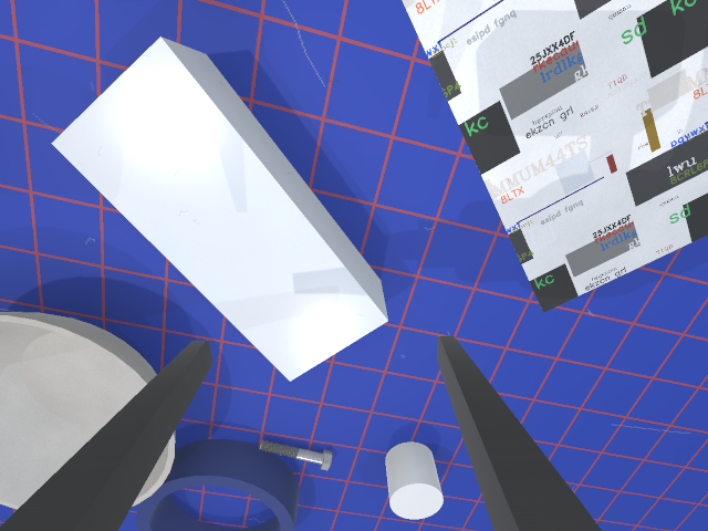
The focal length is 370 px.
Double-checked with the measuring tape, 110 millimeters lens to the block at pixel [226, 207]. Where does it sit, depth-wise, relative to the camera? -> 110 millimeters
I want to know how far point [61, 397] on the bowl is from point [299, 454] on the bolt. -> approx. 116 millimeters
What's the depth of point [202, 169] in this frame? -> approx. 106 millimeters
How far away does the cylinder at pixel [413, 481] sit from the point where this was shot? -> approx. 172 millimeters
